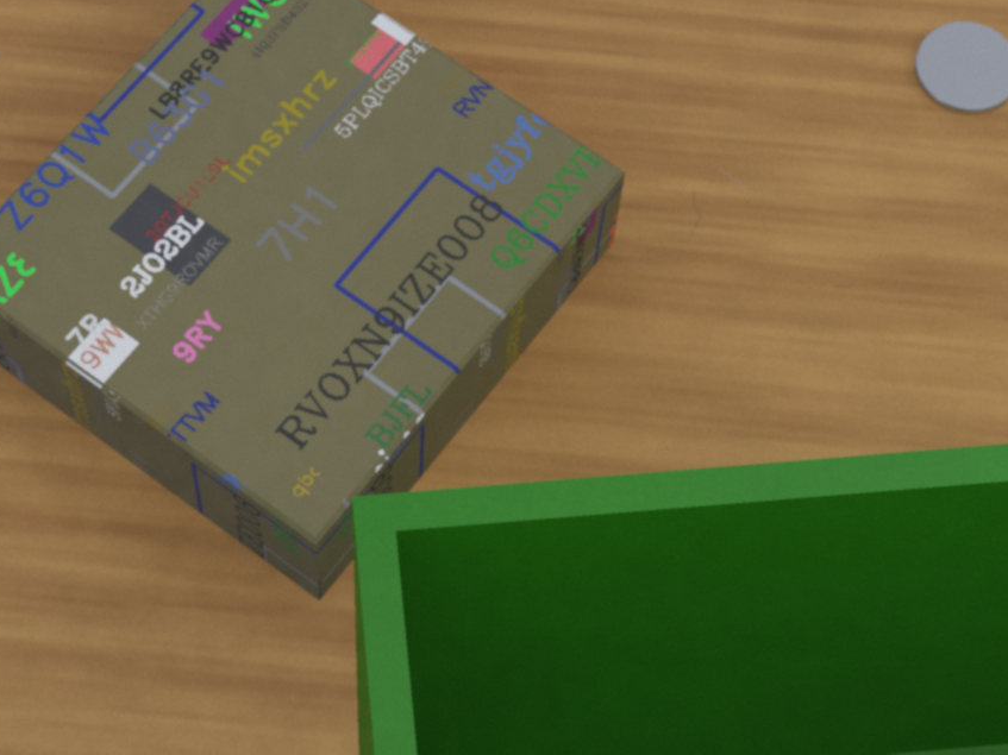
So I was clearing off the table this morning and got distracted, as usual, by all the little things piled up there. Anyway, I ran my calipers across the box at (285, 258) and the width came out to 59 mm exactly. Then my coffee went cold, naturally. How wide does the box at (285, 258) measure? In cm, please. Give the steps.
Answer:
Actual span = 5.9 cm (as stated)
Answer: 5.9 cm
